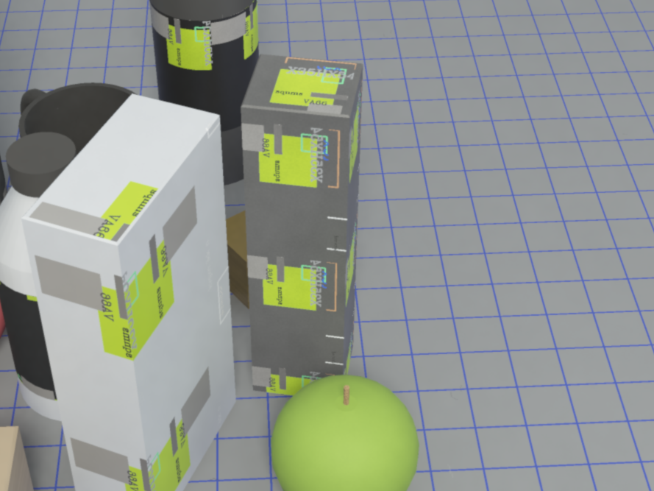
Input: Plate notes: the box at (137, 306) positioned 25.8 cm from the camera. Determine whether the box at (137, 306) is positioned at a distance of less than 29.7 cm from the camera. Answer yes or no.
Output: Yes
